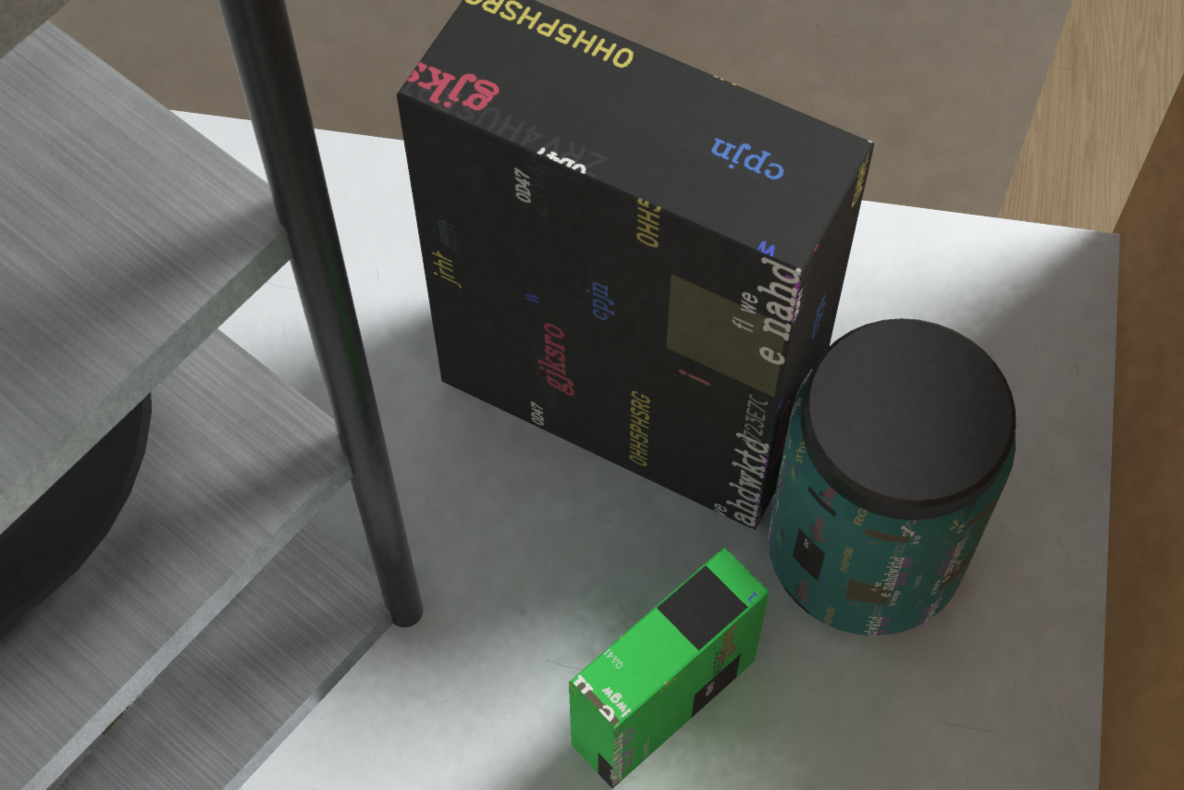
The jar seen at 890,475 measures 8.1 centimeters across.
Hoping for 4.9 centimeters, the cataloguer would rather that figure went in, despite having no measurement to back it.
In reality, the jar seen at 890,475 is 8.1 centimeters wide.
